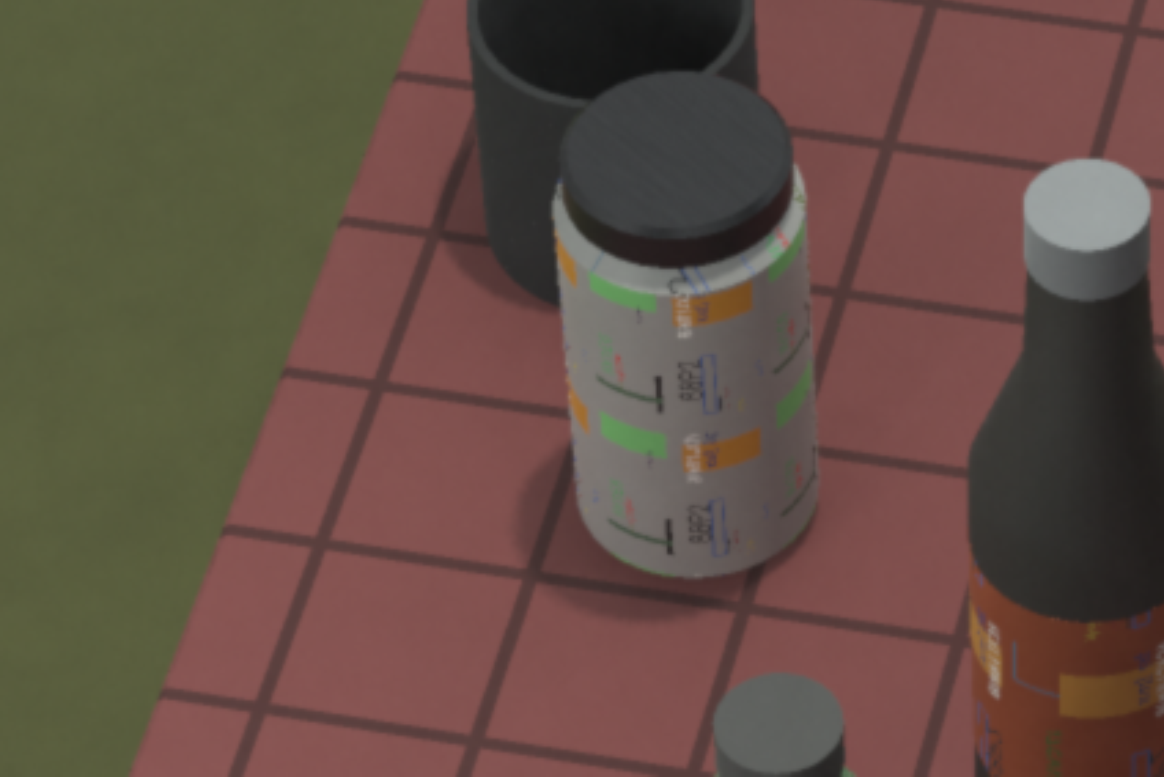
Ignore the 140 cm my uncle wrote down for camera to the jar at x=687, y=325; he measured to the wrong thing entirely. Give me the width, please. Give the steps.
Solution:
Distance from the camera ≈ 189.5 cm
Opposite edges: (564, 330), (811, 318)
Size in pixels = sqrt((811 - 564)^2 + (330 - 318)^2) = 247 px
Focal length ≈ 7320 px
True size = distance from the camera * size in pixels / focal length = 189.5 * 247 / 7320 = 6.4 cm
